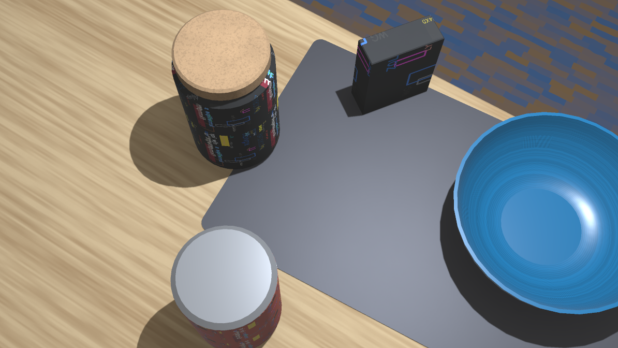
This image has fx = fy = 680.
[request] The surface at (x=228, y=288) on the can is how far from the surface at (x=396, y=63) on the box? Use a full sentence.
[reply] The Euclidean distance from the surface at (x=396, y=63) on the box to the surface at (x=228, y=288) on the can measures 240 millimetres.
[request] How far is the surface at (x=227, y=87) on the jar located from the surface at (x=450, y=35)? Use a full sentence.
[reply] Between the surface at (x=227, y=87) on the jar and the surface at (x=450, y=35), the distance is 1290 millimetres.
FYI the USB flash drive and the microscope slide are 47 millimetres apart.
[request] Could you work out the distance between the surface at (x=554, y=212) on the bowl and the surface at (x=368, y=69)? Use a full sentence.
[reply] The 3D distance between the surface at (x=554, y=212) on the bowl and the surface at (x=368, y=69) comes to 208 millimetres.
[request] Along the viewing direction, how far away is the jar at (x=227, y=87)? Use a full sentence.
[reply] The range from the camera to the jar at (x=227, y=87) is 487 millimetres.
